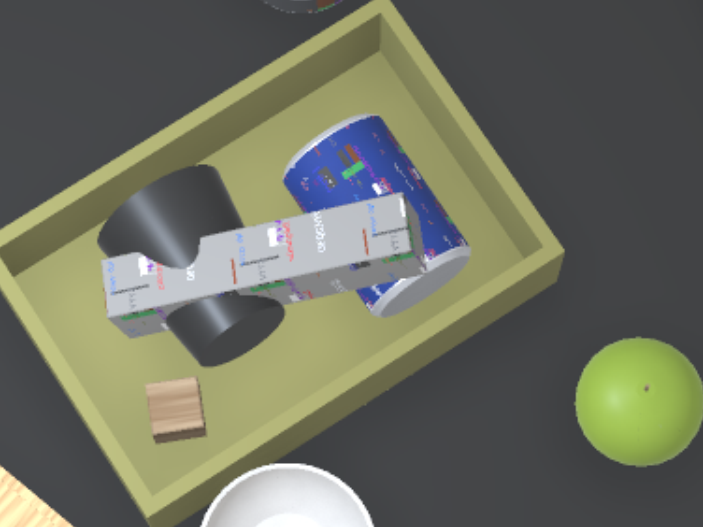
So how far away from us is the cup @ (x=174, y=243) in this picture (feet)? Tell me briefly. Somewhere near 5.3 feet.
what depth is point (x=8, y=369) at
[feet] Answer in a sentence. It's roughly 5.5 feet from the lens.
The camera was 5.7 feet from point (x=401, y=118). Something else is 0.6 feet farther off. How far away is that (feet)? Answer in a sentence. That would be 6.3 feet.
